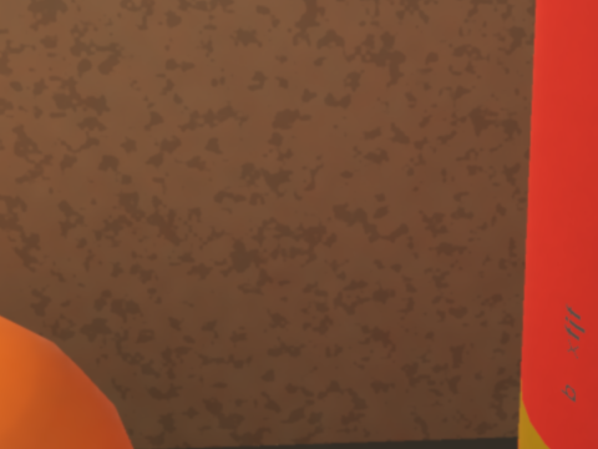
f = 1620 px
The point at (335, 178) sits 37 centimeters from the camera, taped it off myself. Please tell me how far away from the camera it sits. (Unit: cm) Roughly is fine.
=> 37 centimeters
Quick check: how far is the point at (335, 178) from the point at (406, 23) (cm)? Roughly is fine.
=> about 4 centimeters
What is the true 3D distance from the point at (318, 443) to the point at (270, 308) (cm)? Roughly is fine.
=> about 4 centimeters
